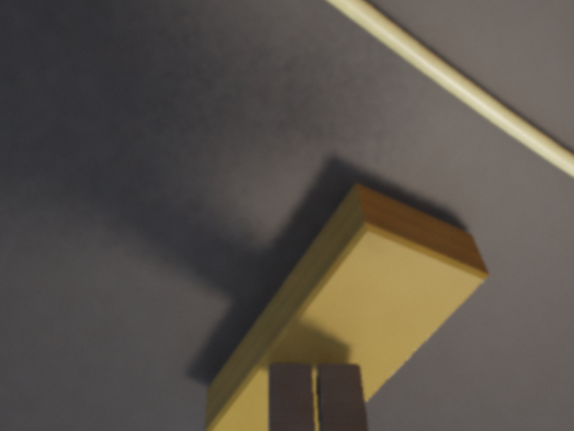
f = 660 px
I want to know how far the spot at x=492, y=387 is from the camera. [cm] 17.8 centimeters from the camera.
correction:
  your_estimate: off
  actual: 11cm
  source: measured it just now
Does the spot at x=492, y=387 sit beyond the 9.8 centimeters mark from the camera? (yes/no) yes
